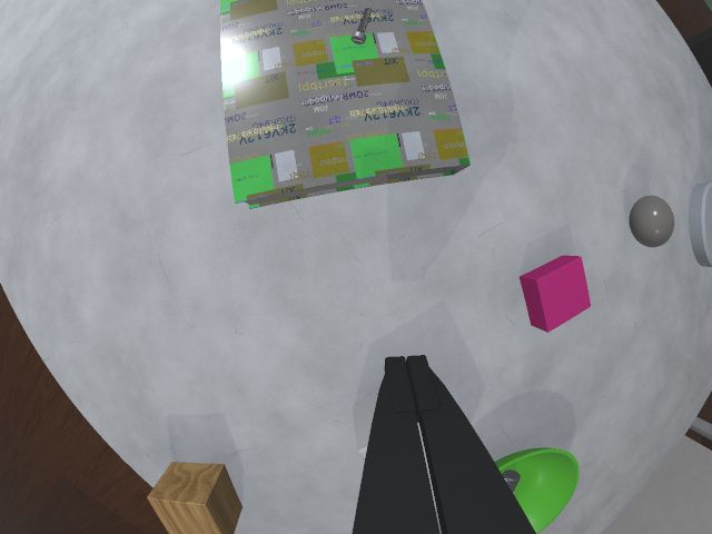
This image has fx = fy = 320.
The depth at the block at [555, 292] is 0.17 m.
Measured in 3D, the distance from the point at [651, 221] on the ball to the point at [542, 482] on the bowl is 0.22 m.
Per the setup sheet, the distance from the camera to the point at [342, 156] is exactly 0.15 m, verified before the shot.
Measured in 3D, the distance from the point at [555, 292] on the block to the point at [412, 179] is 0.11 m.
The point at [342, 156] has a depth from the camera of 0.15 m.
